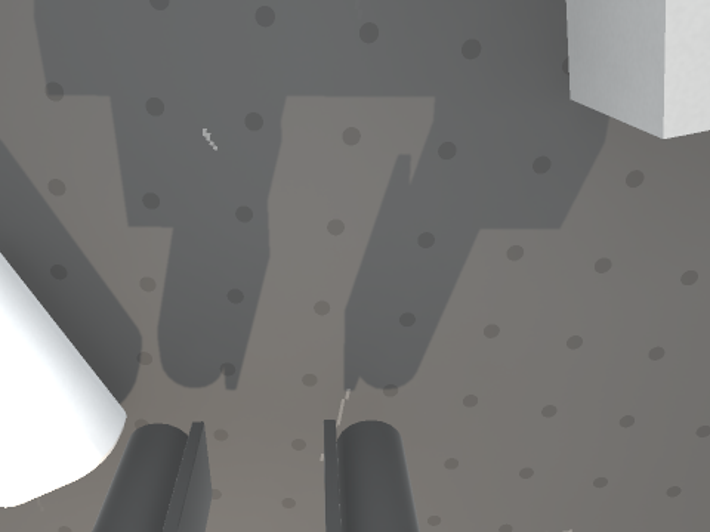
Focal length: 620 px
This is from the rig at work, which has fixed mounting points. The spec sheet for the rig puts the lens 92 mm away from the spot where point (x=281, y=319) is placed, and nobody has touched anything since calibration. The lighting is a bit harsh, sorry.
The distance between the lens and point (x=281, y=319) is 92 mm.
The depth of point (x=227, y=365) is 95 mm.
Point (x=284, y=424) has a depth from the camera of 100 mm.
